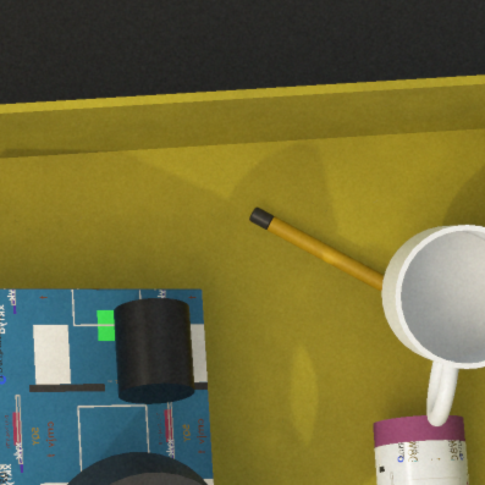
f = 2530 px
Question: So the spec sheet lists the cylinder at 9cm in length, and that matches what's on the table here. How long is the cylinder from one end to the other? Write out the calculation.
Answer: Real size ≈ 9.0 cm (your figure)
Answer: 9.0 cm
